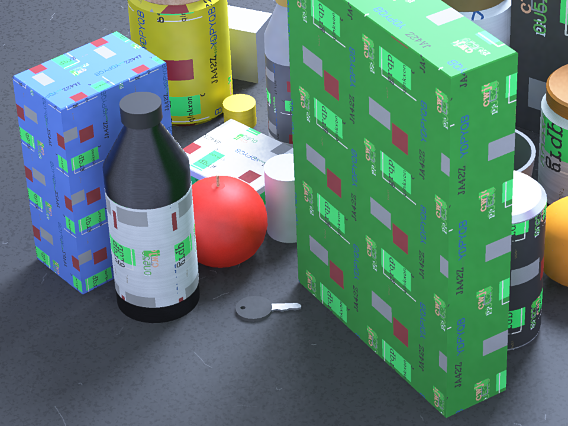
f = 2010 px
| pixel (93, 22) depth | 1.88 metres |
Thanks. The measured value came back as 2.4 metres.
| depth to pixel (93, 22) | 2.4 metres |
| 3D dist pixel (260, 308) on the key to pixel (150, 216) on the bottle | 0.16 metres |
